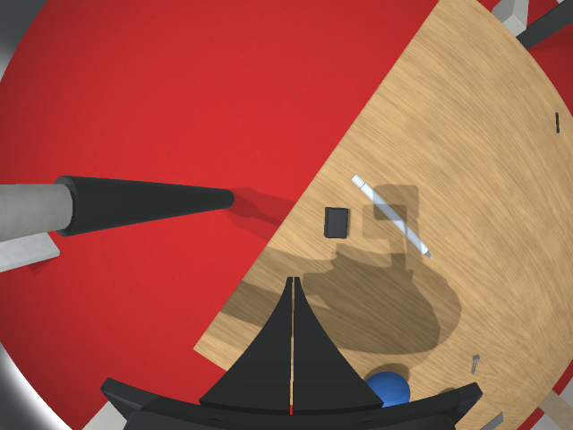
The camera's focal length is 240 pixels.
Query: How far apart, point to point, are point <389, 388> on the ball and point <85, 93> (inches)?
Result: 78.9 inches
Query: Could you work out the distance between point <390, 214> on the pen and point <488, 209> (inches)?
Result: 6 inches
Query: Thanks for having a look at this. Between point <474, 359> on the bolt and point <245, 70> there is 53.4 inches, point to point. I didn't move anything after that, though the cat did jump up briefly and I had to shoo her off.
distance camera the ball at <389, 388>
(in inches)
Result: 8.3 inches
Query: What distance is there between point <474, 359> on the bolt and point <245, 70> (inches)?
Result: 53.4 inches
